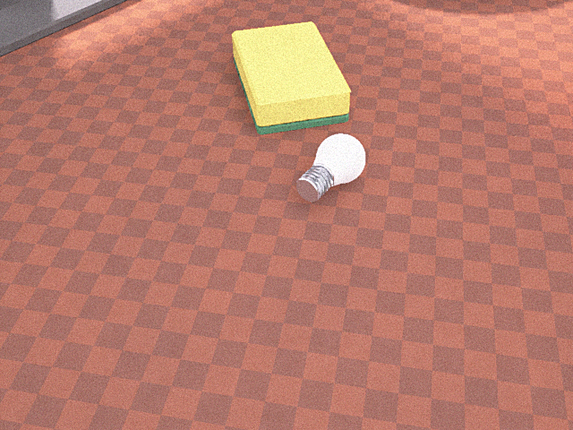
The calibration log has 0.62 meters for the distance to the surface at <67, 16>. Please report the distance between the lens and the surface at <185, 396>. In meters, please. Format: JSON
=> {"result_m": 0.338}
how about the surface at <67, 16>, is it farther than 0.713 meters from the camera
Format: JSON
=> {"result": false}
